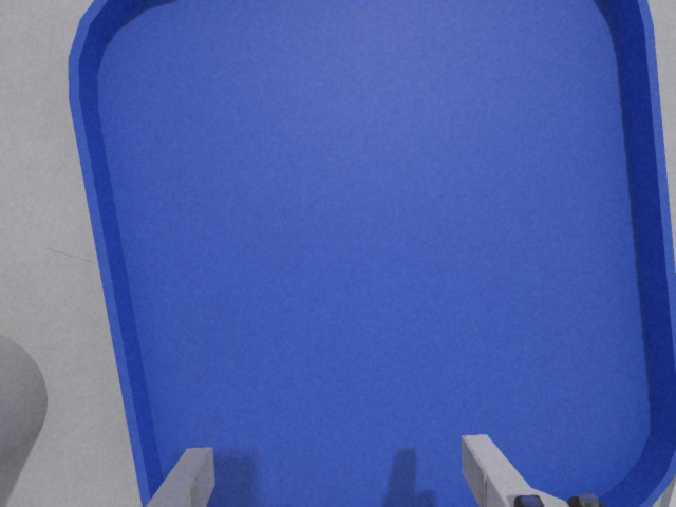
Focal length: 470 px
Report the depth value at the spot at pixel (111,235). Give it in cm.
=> 20.7 cm
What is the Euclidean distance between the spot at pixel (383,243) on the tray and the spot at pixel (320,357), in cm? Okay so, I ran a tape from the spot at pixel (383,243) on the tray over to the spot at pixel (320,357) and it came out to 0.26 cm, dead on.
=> I think there's been a mix-up: it looks like 6.3 cm, not 0.26 cm.
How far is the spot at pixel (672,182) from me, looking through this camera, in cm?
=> 23.1 cm
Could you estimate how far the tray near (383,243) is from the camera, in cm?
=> 22.3 cm
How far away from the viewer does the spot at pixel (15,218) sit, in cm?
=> 21.6 cm
